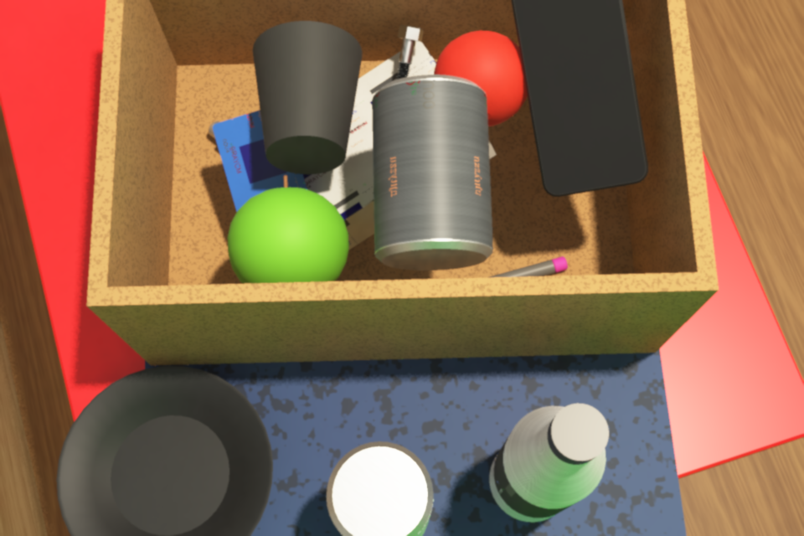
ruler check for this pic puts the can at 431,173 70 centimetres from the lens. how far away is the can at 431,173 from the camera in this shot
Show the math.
Distance = 70.0 cm, as given
So the depth is 70.0 cm.
